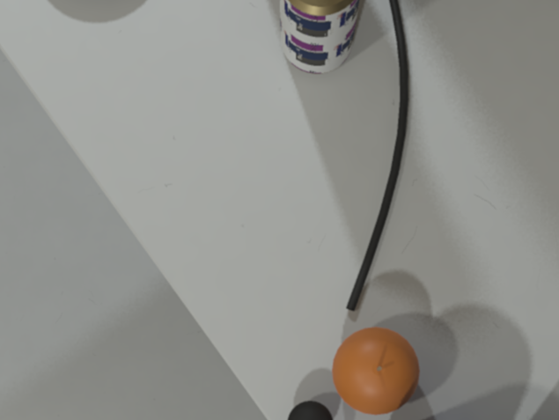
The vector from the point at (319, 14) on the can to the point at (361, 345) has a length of 22 cm.
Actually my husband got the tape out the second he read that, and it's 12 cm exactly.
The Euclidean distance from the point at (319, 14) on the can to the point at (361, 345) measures 12 cm.
